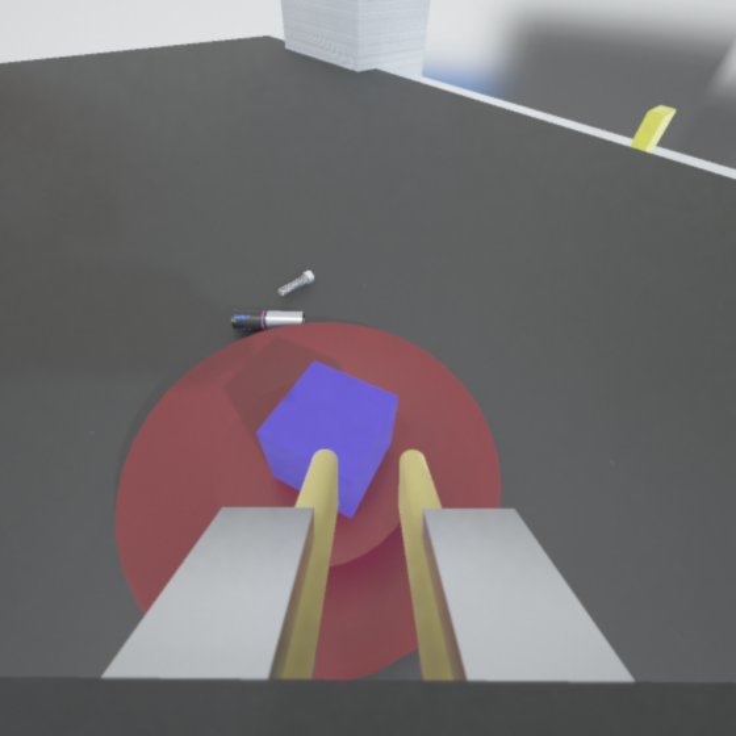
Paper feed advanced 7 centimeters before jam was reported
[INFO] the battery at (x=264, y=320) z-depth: 33 centimeters
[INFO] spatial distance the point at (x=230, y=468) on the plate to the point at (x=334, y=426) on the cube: 10 centimeters
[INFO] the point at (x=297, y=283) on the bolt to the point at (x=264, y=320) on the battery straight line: 7 centimeters
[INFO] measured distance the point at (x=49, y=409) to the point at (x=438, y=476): 30 centimeters
